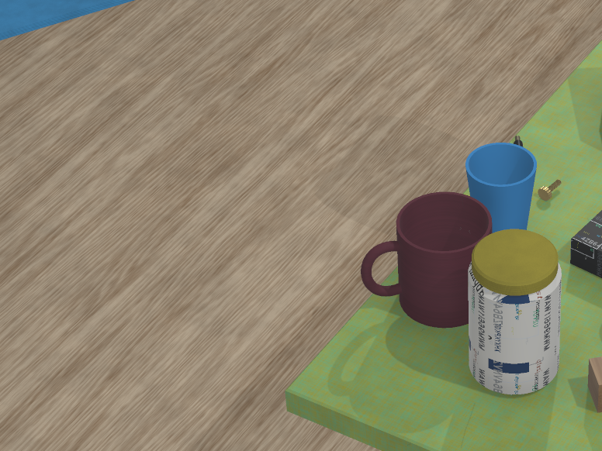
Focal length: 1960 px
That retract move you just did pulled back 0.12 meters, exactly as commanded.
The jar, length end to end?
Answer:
0.15 meters
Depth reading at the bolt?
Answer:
1.96 meters
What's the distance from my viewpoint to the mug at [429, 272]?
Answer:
1.79 meters
